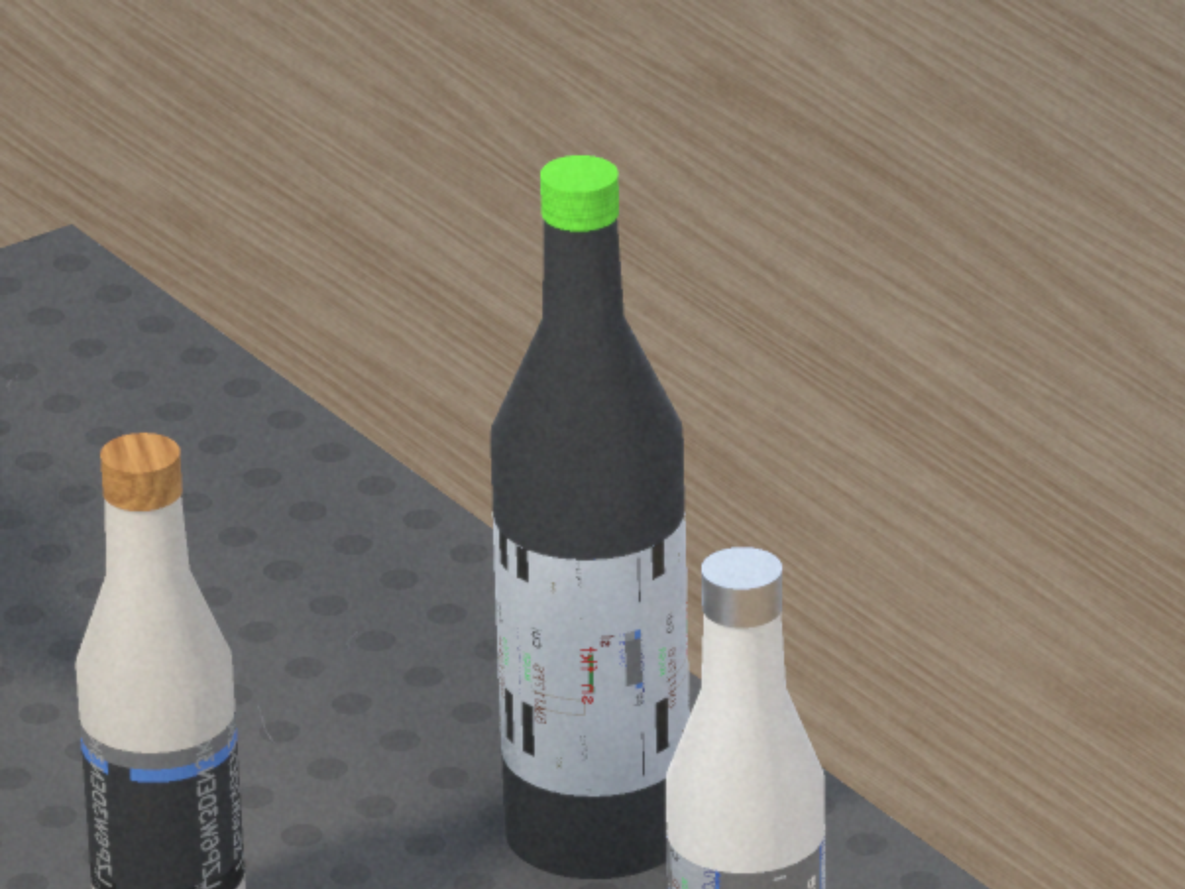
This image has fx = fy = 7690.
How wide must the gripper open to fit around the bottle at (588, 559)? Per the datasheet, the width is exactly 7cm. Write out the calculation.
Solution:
Real size = 7.0 cm (your figure)
Answer: 7.0 cm
